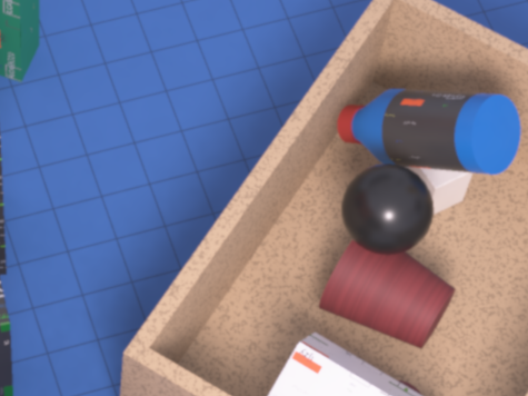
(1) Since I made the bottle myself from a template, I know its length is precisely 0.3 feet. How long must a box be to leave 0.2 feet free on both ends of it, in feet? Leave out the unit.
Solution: 0.7
